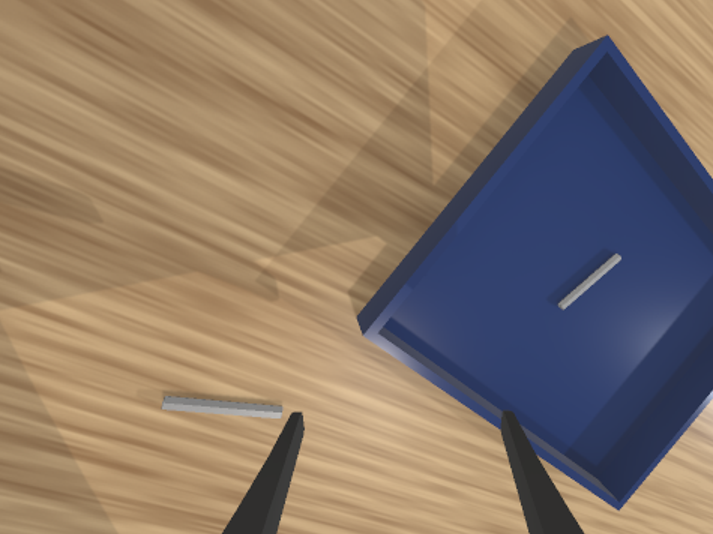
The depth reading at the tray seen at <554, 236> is 14.1 cm.
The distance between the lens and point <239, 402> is 14.1 cm.
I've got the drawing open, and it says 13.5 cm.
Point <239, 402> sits 13.5 cm from the camera.
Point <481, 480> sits 16 cm from the camera.
